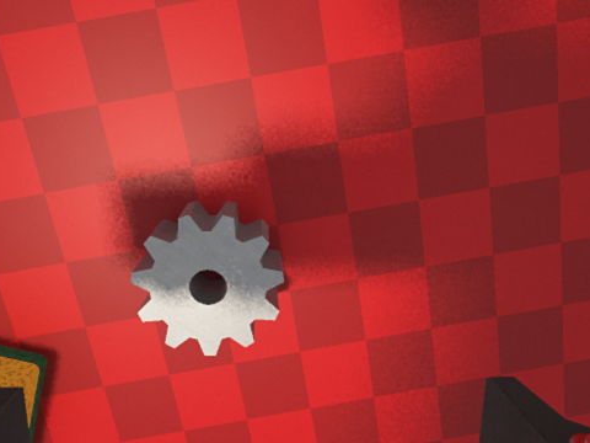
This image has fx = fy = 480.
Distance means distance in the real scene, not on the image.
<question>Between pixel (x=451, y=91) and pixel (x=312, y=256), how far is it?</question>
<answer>3.2 inches</answer>
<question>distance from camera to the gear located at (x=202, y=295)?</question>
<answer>6.8 inches</answer>
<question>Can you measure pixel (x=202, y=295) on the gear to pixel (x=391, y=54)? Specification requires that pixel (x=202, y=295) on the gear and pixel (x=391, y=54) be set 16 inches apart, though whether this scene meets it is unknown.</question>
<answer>4.3 inches</answer>
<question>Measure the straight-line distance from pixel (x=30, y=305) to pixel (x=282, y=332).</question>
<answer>4 inches</answer>
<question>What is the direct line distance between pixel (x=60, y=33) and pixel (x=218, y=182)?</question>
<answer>2.9 inches</answer>
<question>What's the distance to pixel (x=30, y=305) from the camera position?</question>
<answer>7.4 inches</answer>
